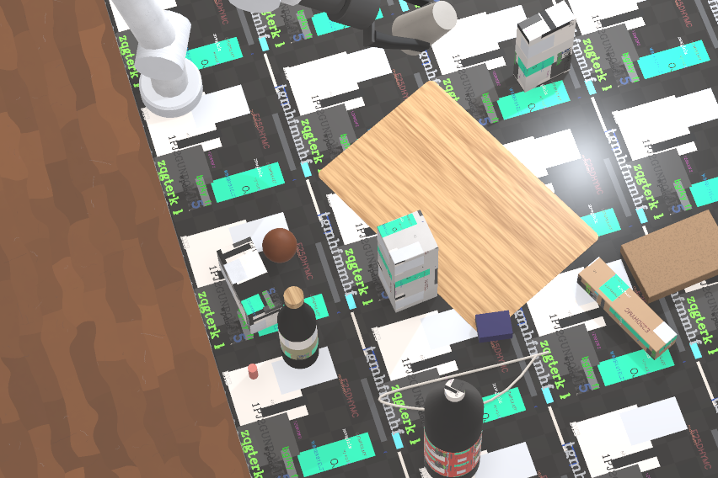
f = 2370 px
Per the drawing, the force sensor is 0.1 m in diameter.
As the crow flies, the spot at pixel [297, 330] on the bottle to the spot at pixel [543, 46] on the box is 0.6 m.
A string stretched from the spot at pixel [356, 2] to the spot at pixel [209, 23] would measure 0.5 m.
